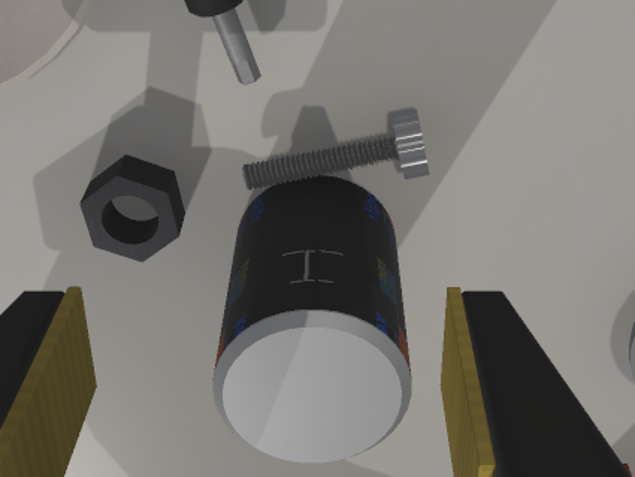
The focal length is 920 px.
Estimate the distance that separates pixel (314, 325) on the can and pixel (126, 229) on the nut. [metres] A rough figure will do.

about 0.13 m

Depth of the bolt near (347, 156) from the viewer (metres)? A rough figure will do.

about 0.39 m

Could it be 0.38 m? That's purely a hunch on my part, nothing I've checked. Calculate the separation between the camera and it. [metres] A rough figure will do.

about 0.39 m

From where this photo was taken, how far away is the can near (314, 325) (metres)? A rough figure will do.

about 0.33 m

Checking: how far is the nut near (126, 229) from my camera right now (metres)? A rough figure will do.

about 0.42 m

